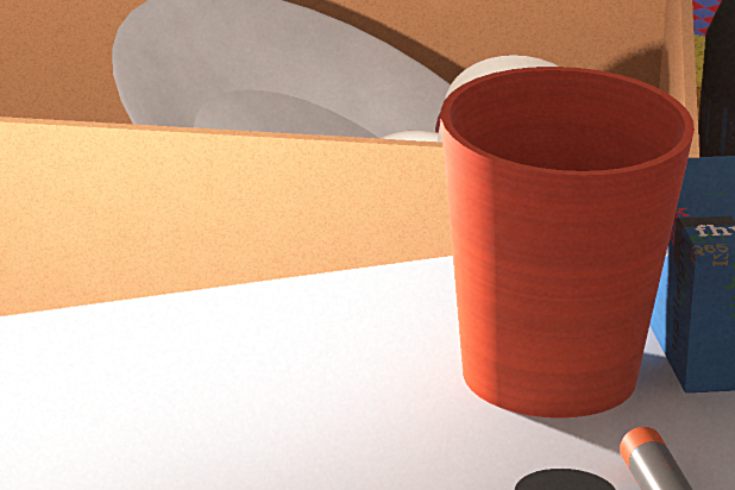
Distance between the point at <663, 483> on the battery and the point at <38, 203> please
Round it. roughly 0.5 m
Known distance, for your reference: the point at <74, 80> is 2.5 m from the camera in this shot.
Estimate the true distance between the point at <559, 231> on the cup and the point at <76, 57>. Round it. It comes to 0.8 m.
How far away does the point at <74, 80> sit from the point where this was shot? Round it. According to the information above, 2.5 m.
